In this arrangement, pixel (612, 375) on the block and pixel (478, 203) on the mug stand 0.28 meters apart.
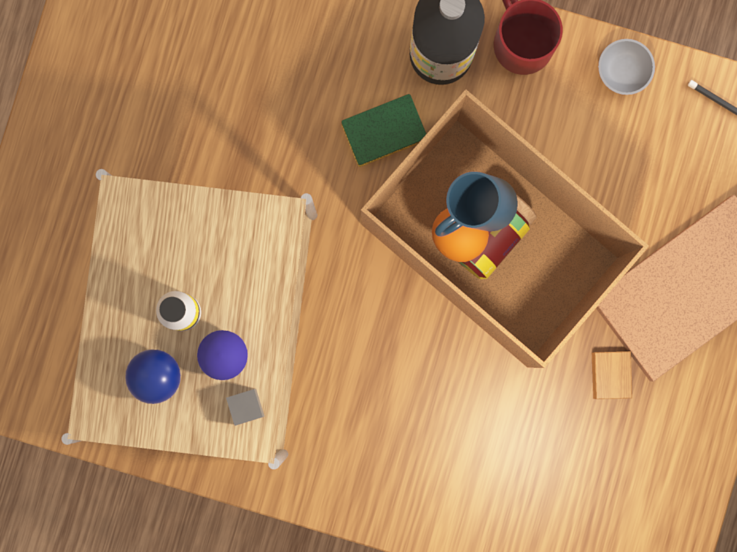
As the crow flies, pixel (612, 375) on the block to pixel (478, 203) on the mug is 0.28 meters.
